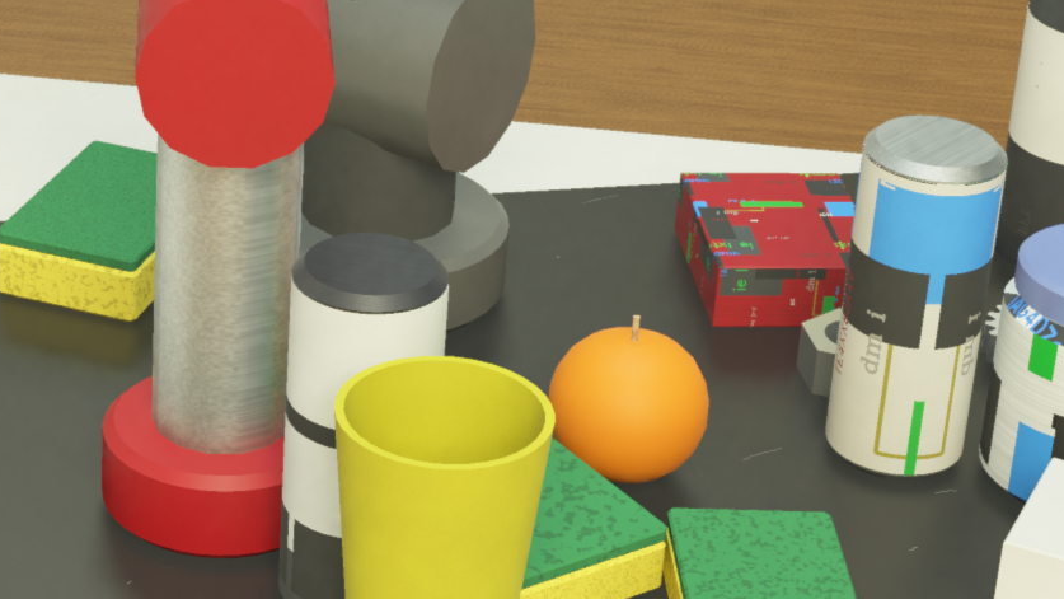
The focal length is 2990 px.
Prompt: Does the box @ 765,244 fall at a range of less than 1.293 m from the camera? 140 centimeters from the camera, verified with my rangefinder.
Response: no

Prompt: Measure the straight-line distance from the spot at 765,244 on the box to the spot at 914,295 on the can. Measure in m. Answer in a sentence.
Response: It comes to 0.17 m.

